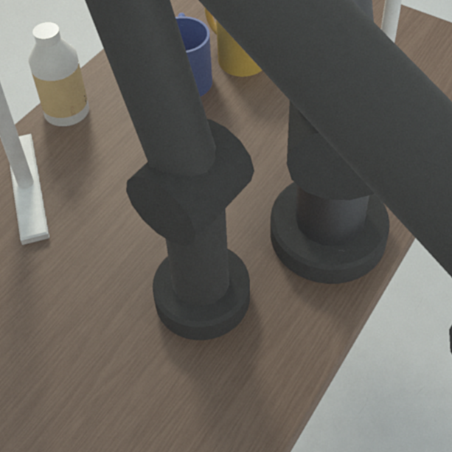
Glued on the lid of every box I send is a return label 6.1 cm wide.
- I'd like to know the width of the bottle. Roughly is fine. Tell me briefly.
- The bottle: about 6 cm.
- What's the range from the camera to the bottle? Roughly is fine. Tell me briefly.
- Depth: 91 cm.
